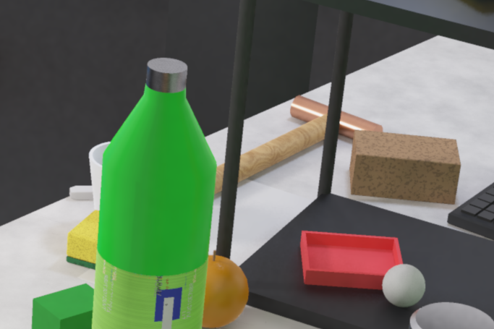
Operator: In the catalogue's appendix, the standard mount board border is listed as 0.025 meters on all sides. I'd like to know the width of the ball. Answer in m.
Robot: roughly 0.04 meters
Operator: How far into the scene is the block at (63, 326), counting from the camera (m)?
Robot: roughly 1.52 meters
